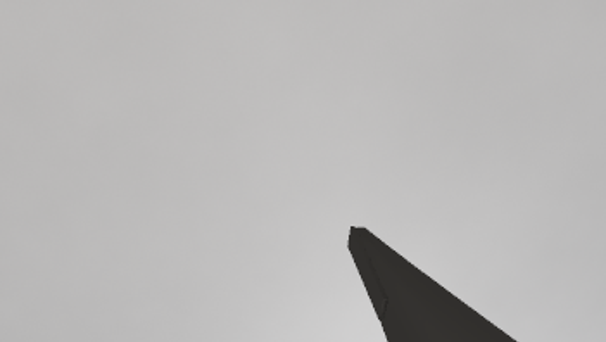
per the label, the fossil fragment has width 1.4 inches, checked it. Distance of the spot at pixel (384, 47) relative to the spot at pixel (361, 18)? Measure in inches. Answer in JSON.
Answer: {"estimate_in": 0.5}
